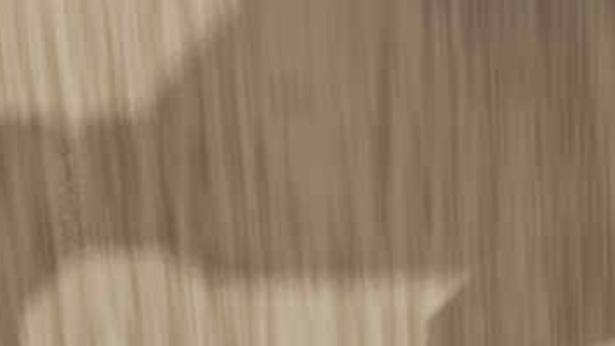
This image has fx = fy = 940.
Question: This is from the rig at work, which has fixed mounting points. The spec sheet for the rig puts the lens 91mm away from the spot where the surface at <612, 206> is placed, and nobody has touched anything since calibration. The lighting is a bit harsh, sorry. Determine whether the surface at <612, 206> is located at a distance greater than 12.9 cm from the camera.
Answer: Nope.

